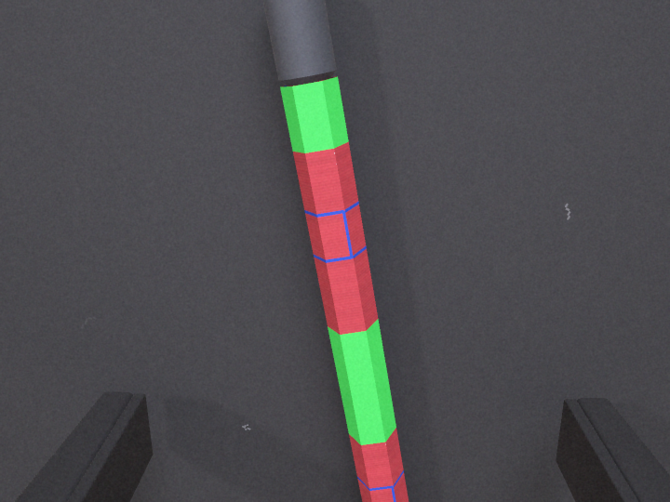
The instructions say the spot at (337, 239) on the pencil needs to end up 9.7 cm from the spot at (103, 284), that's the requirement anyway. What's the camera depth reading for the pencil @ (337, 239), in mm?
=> 94 mm
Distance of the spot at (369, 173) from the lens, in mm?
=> 99 mm
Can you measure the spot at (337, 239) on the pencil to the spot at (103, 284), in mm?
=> 43 mm
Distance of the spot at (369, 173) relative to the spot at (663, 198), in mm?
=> 48 mm
